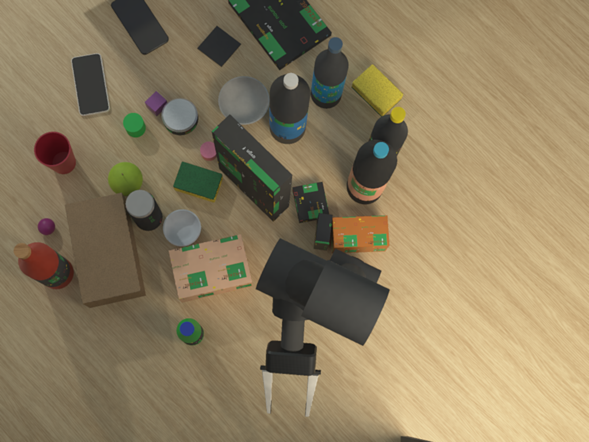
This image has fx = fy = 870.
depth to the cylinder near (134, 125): 2 metres.
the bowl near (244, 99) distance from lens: 2.1 metres.
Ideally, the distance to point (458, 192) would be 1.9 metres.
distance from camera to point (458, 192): 2.1 metres.
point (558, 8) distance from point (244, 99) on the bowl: 0.8 metres.
